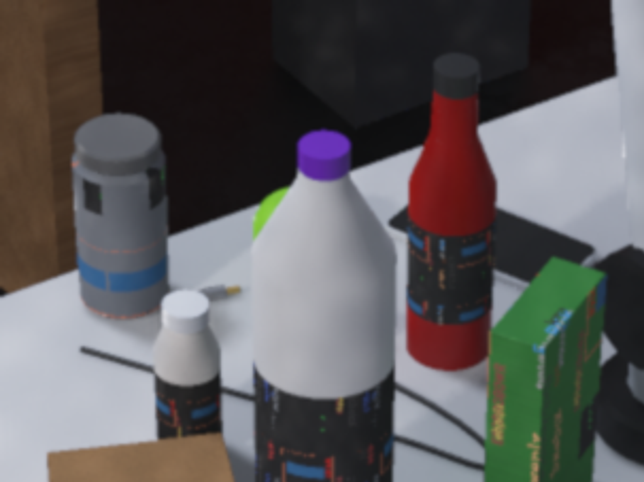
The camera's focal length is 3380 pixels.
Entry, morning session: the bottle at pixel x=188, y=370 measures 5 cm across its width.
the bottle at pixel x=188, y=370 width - 5 cm
